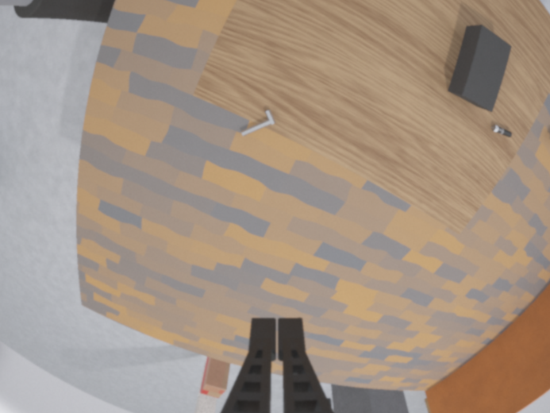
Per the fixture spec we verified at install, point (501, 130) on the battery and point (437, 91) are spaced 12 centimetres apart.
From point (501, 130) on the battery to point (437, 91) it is 12 centimetres.
